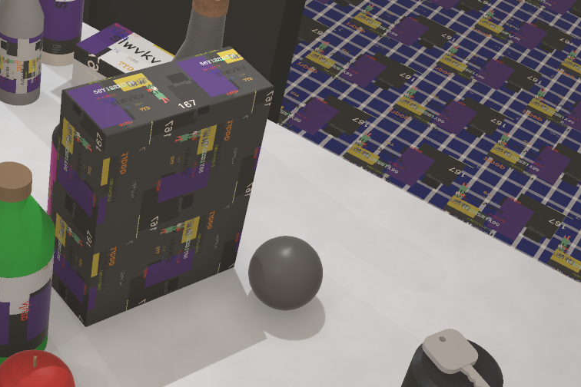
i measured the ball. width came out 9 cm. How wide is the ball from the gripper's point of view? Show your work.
Physical span ≈ 9.0 cm, as given
No estimate is needed, so the answer is 9.0 cm.
